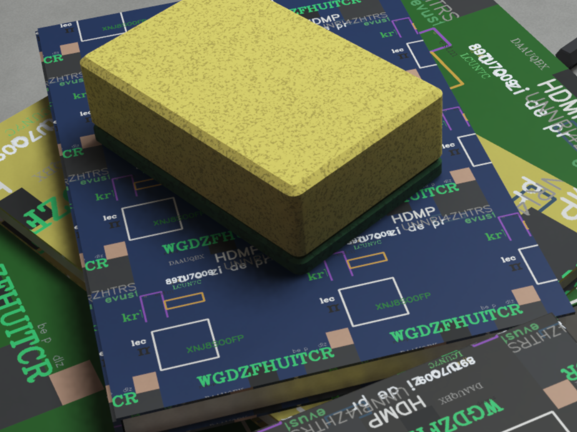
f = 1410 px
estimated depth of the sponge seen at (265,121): 38.8 cm
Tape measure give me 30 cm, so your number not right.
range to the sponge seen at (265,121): 30 cm
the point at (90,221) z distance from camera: 31.7 cm
